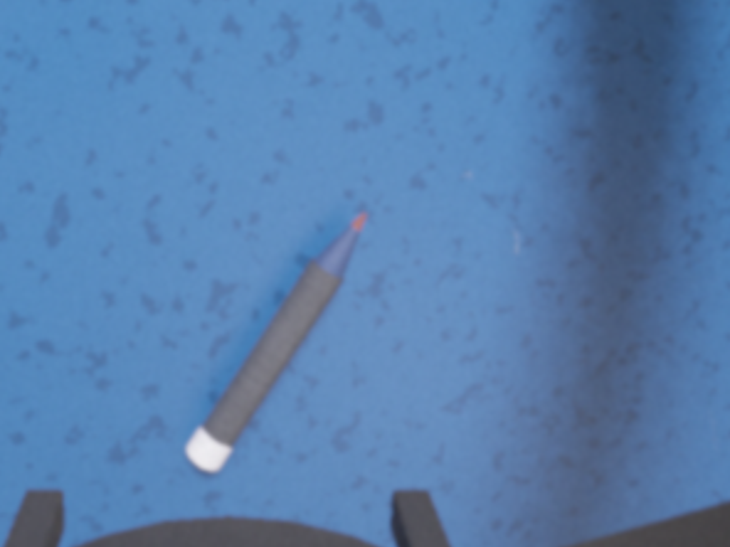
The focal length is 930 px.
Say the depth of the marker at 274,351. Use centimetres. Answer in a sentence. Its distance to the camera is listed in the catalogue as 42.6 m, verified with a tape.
About 42.6 centimeters, going by the photo. Is 42.6 m a typo?

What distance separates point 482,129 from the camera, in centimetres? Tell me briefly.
Somewhere near 43.7 centimeters.

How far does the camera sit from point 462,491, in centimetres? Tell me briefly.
52.6 centimeters or so.

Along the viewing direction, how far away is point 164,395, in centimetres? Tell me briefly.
43.5 centimeters or so.

